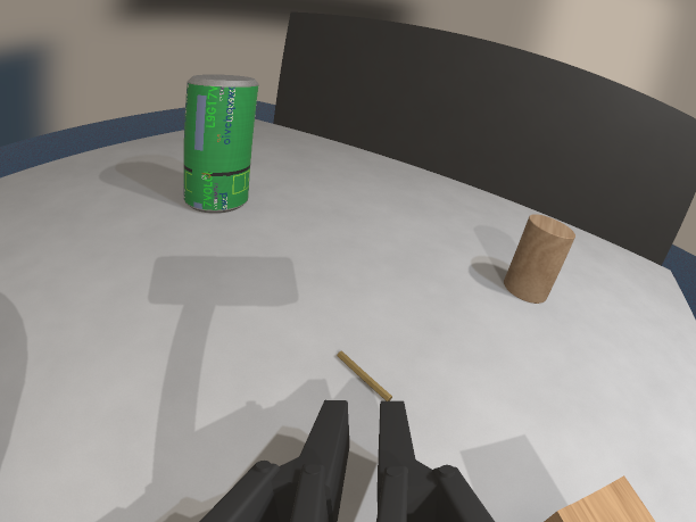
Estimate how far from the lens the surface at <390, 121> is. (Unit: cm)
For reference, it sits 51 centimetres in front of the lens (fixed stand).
51 cm

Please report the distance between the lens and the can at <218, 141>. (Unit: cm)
roughly 23.4 cm

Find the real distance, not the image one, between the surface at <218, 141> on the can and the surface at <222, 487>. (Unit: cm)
roughly 20.4 cm

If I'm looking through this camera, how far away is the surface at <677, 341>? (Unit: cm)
roughly 20.4 cm

